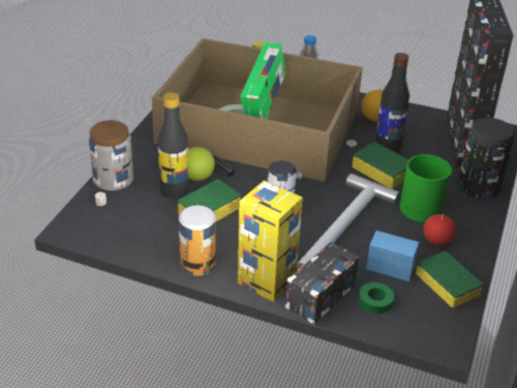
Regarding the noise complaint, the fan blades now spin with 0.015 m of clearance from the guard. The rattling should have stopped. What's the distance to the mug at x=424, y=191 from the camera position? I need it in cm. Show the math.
True size ≈ 13.6 cm
Edge pixels: (418, 221), (431, 155)
Apparent size = √((431 − 418)² + (221 − 155)²) = 67 px
Focal length ≈ 840 px
Distance = focal length × true size / apparent size = 840 × 13.6 / 67 = 170.5 cm
